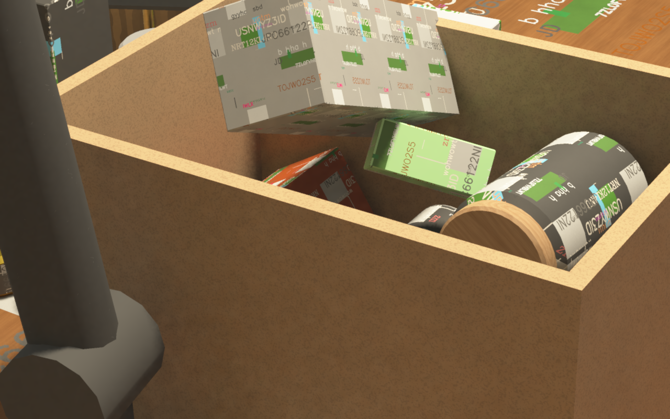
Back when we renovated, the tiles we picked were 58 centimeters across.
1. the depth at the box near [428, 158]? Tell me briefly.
That's 99.1 centimeters.
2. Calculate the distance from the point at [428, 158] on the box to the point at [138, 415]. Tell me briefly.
roughly 24.5 centimeters
